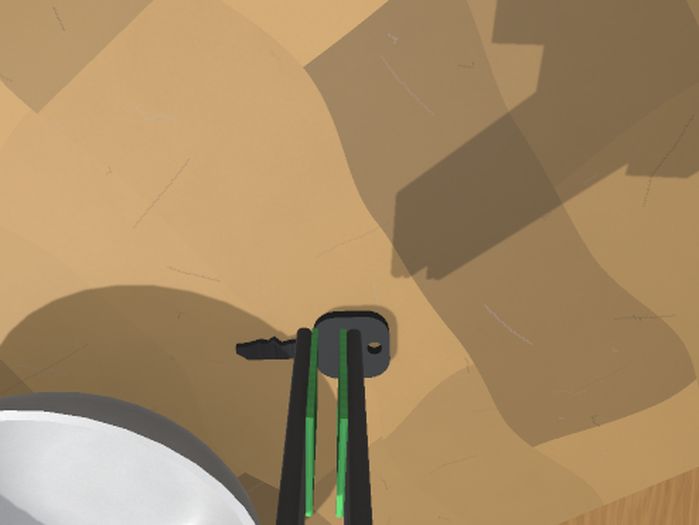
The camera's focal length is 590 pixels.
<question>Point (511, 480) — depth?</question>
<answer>185 millimeters</answer>
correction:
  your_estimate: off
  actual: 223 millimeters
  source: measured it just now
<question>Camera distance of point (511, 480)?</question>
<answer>223 millimeters</answer>
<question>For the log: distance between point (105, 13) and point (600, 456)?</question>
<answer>213 millimeters</answer>
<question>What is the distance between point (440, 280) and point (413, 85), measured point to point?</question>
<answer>60 millimeters</answer>
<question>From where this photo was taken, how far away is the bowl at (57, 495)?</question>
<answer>225 millimeters</answer>
